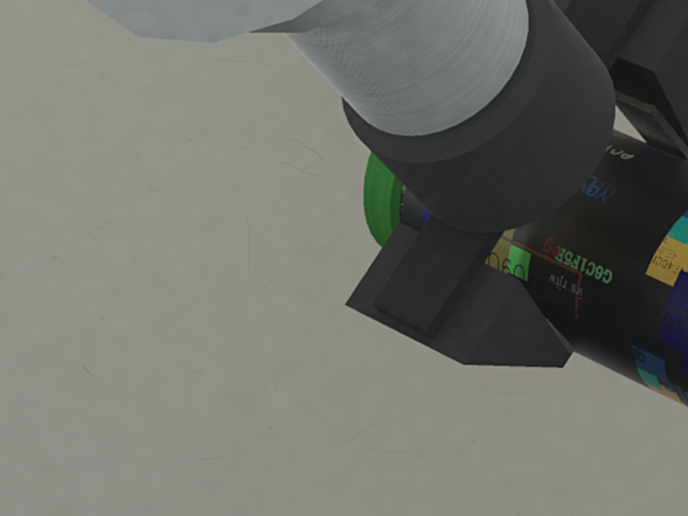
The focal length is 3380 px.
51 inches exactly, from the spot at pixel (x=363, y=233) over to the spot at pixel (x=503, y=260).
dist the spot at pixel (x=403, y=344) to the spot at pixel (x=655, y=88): 50 inches
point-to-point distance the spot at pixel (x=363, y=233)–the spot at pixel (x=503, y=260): 51 inches
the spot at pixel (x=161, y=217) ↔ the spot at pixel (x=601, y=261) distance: 52.3 inches
